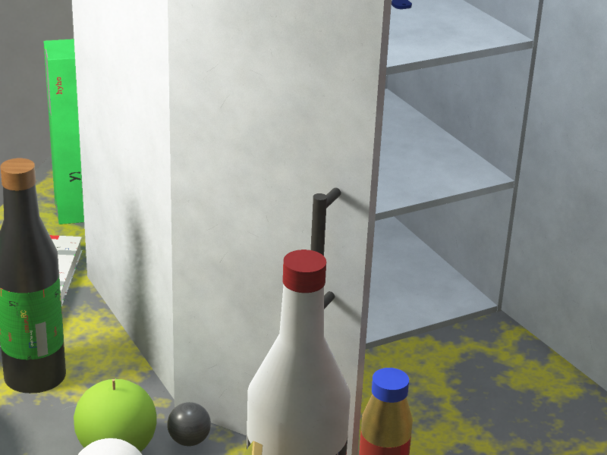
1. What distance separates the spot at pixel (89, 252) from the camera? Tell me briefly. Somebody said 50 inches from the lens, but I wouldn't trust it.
Seen from the camera, the spot at pixel (89, 252) lies at a depth of 54.8 inches.
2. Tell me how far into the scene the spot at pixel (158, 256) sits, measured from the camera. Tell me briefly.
The distance between the lens and the spot at pixel (158, 256) is 46.8 inches.
